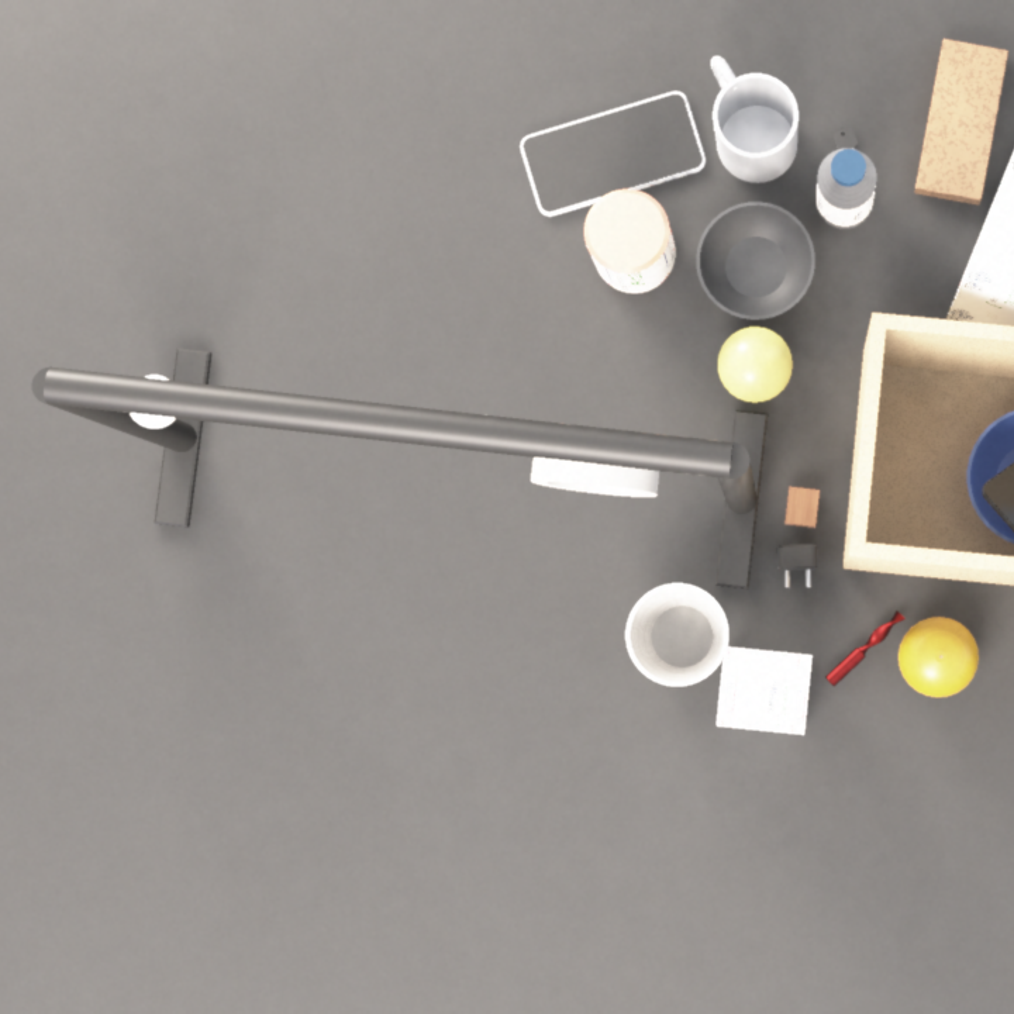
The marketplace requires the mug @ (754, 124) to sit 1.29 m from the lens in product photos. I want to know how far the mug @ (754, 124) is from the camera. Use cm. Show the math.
Actual size ≈ 7.6 cm
Edges: (714, 120), (797, 117)
Size in the image = √((797 − 714)² + (120 − 117)²) = 83 px
Focal length ≈ 2320 px
Distance from the camera = focal length × actual size / size in the image = 2320 × 7.6 / 83 = 212.4 cm
